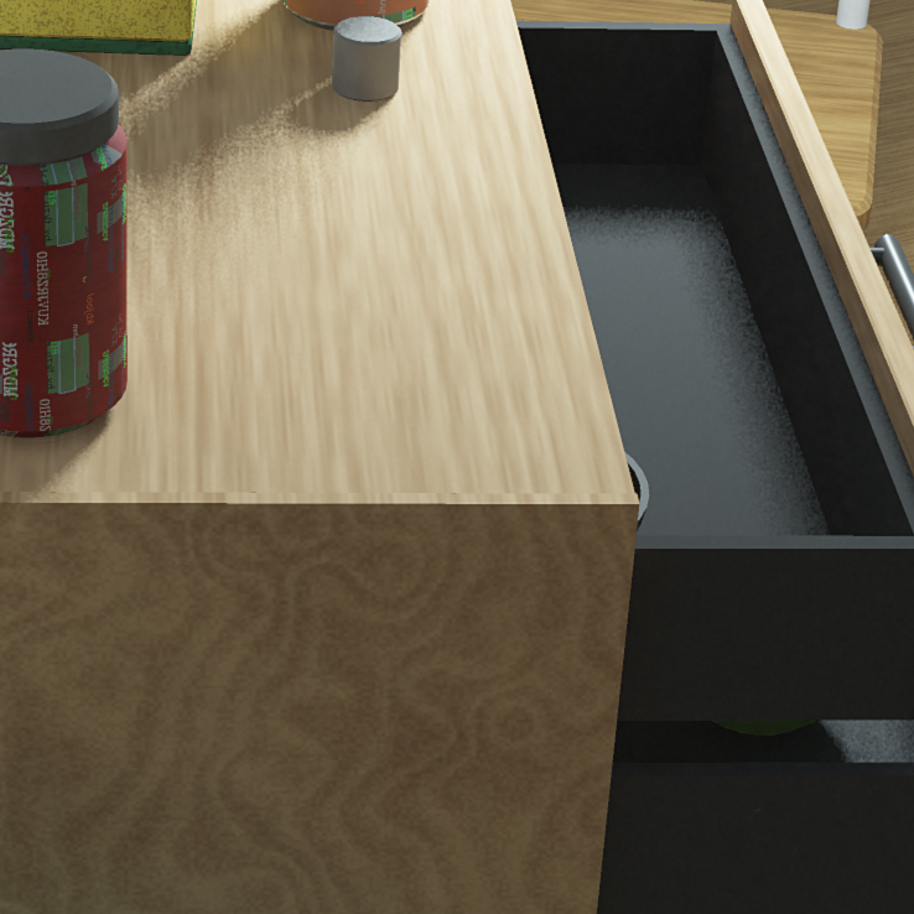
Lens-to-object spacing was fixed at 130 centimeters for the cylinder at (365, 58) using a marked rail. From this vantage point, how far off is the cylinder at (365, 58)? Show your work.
Depth ≈ 130.0 cm (given)
Answer: 130.0 cm
